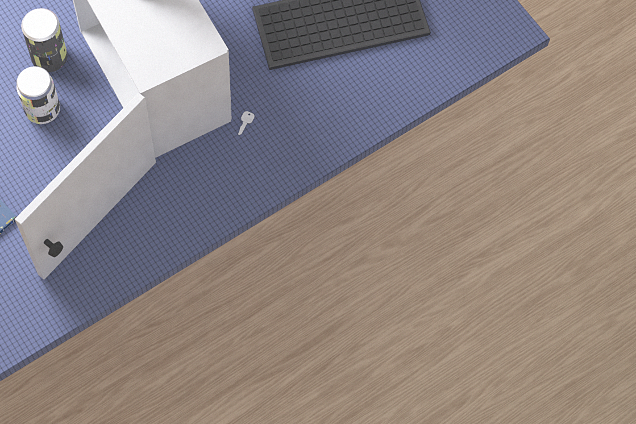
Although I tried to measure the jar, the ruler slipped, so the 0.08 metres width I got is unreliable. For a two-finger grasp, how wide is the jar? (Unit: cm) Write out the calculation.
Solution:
Distance ≈ 245.2 cm
Opposite edges: (20, 101), (55, 89)
Span in the image = √((55 - 20)² + (101 - 89)²) = 37 px
Focal length ≈ 1420 px
Physical span = distance × span in the image / focal length = 245.2 × 37 / 1420 = 6.4 cm
